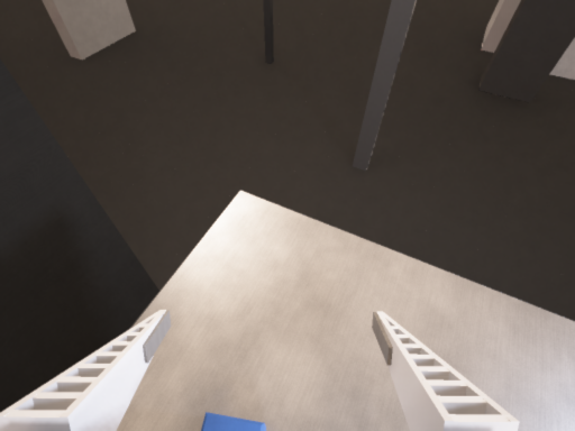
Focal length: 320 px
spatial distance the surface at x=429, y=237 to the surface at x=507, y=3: 75 in
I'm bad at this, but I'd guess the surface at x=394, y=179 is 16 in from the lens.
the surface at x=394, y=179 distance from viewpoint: 61 in
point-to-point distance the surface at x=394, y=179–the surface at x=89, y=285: 53 in
